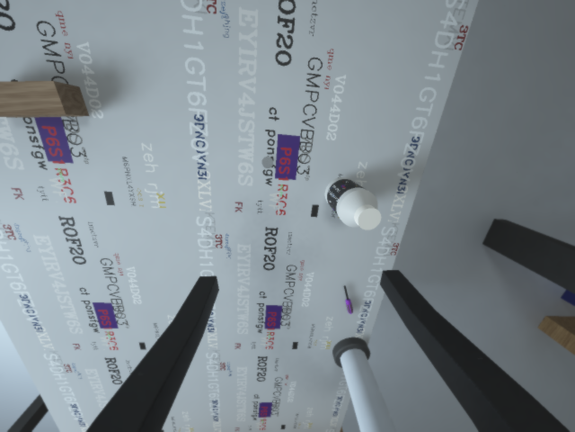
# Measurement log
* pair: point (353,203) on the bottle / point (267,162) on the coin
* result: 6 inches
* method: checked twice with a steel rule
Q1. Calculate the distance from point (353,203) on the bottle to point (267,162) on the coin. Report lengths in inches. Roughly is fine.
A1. 6 inches

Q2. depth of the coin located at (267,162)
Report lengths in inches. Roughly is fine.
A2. About 14 inches

